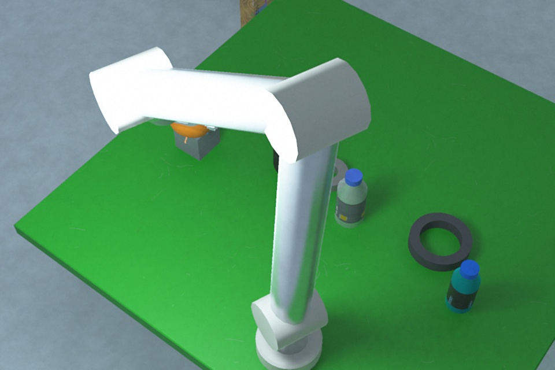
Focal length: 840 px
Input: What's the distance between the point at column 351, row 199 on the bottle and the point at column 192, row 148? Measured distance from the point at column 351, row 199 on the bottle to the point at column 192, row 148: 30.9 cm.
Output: 30.9 cm
